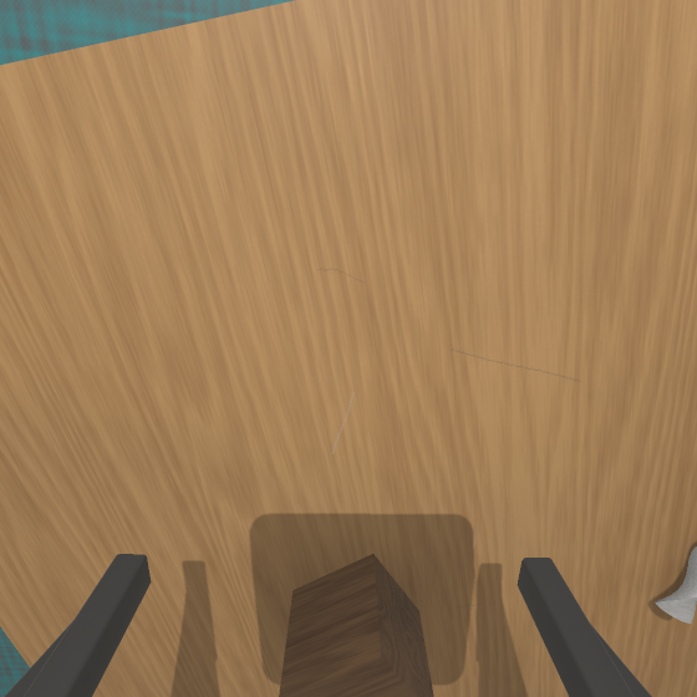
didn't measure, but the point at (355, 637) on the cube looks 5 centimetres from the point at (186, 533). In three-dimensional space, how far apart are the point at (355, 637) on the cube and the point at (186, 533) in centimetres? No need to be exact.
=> Straight line: 6 centimetres.
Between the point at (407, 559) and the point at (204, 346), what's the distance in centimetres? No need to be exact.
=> That's roughly 10 centimetres.
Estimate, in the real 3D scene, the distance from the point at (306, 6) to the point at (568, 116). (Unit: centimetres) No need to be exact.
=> That's roughly 6 centimetres.
